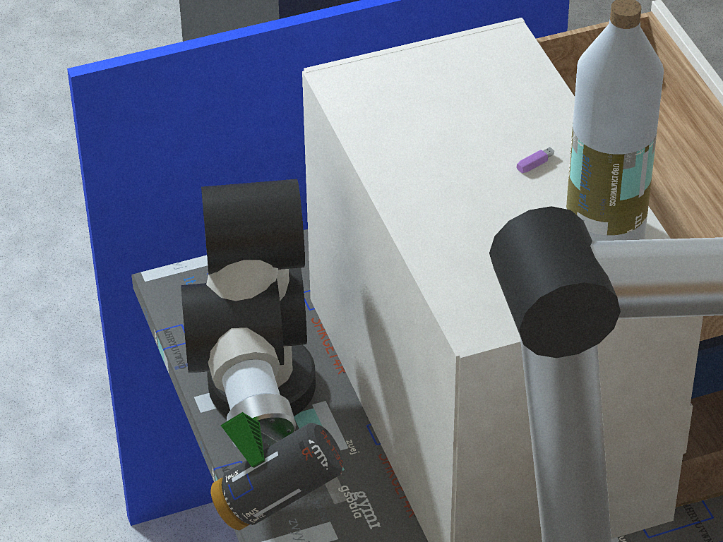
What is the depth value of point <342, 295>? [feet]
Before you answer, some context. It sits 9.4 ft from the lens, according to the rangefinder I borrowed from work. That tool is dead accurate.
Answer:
Depth: 9.4 ft.
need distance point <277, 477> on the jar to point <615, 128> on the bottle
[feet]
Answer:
1.9 ft
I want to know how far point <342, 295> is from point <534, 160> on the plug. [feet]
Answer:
1.2 ft
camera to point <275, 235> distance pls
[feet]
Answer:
That's 8.7 ft.
